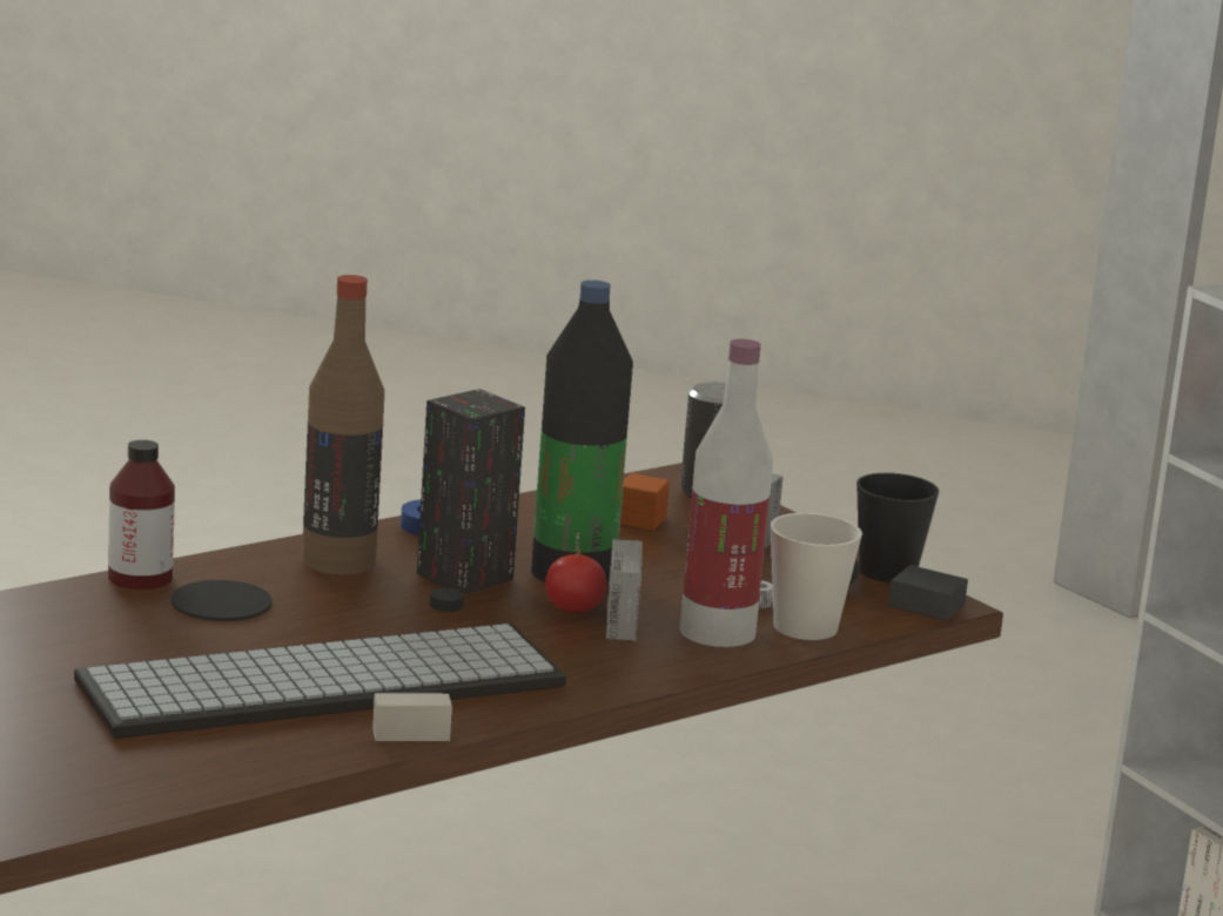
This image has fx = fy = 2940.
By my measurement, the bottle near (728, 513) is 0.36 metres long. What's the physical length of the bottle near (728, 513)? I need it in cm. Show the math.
Actual size ≈ 36.0 cm (your figure)
There's nothing to calculate: the length is 36.0 cm.
